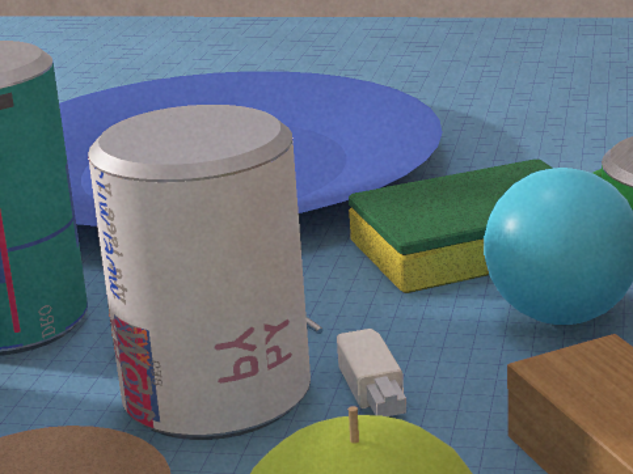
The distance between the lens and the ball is 0.535 m.
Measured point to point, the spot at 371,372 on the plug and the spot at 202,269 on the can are 0.084 m apart.
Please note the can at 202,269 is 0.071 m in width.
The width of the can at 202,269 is 0.071 m.
